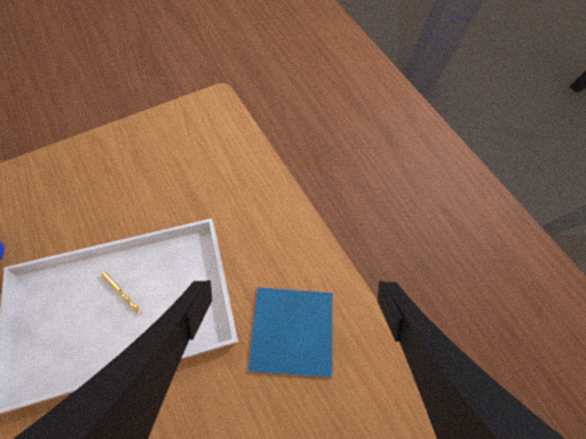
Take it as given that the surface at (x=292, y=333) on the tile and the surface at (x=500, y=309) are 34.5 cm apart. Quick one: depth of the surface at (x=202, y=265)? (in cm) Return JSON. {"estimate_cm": 50.6}
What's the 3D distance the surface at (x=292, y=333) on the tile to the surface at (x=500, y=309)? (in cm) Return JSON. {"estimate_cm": 34.5}
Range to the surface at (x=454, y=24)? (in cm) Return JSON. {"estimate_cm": 203}
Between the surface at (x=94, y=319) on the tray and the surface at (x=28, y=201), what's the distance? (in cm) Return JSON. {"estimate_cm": 26}
